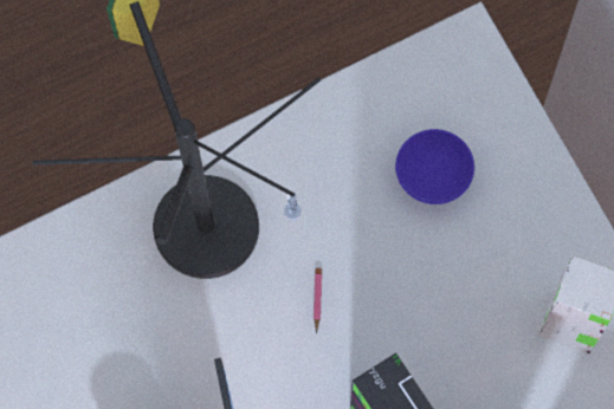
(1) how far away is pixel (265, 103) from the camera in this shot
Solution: approximately 3.49 m
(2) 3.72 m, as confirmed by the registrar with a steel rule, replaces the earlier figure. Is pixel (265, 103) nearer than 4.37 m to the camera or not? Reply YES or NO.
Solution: YES
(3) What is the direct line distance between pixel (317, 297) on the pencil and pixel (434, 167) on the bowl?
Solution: approximately 0.25 m
